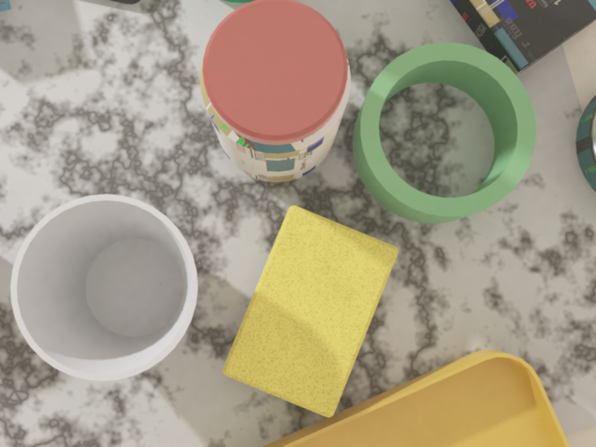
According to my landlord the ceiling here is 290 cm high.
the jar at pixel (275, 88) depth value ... 36.1 cm
